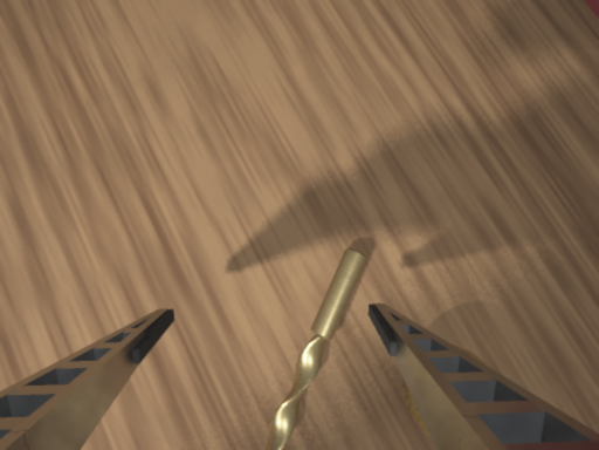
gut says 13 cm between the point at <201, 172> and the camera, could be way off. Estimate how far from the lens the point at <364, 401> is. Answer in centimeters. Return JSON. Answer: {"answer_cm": 15}
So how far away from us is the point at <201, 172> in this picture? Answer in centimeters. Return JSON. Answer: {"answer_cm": 16.9}
